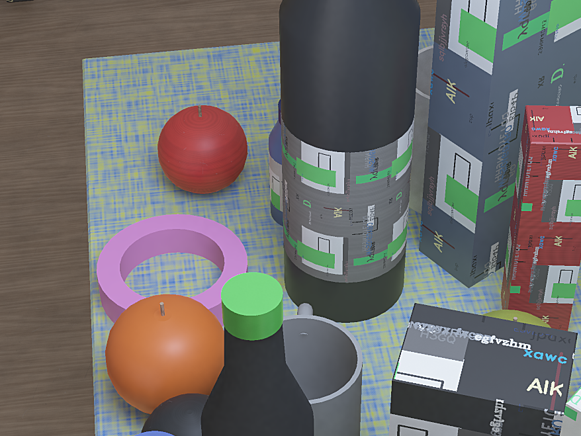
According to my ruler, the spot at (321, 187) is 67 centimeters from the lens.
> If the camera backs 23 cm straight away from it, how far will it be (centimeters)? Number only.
90
